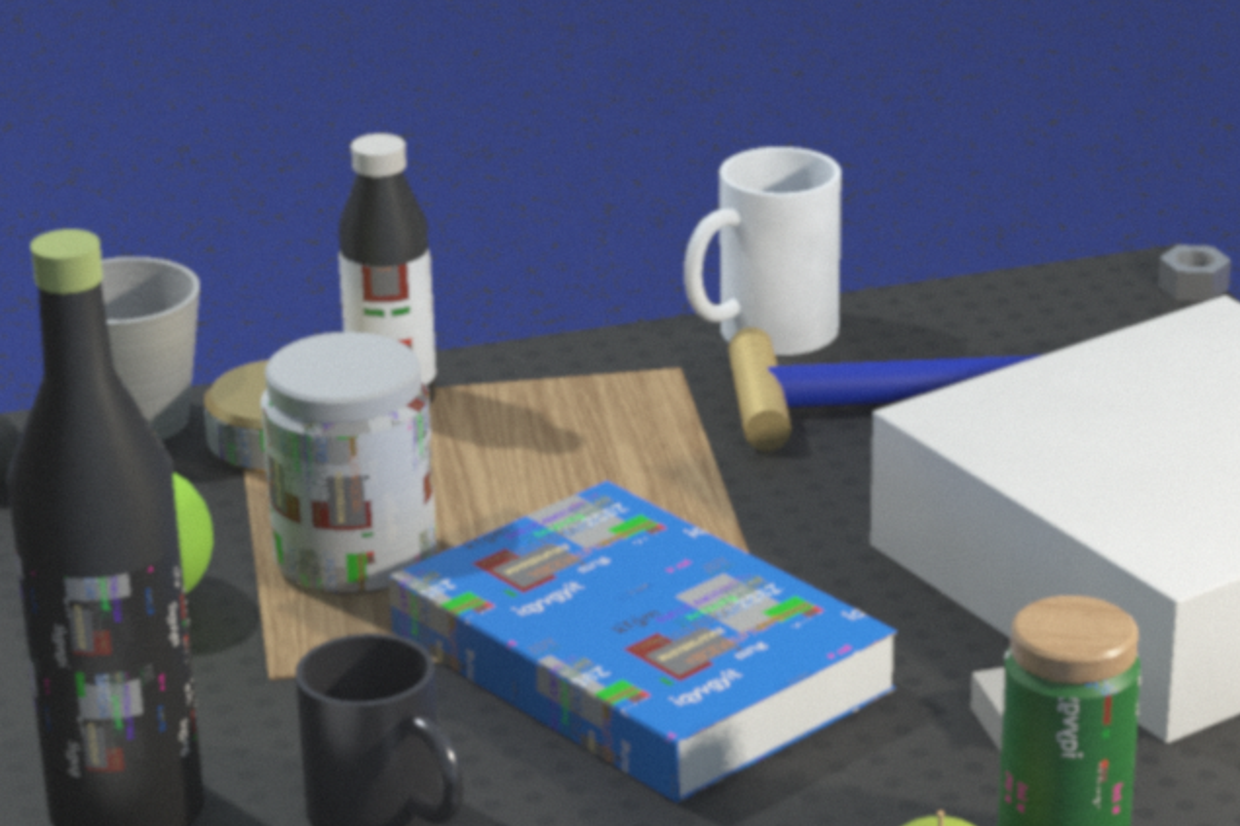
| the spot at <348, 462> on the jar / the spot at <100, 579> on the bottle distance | 0.8 ft |
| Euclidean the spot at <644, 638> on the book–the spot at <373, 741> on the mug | 0.6 ft |
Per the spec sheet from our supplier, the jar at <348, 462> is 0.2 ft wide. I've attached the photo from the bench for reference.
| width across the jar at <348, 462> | 0.2 ft |
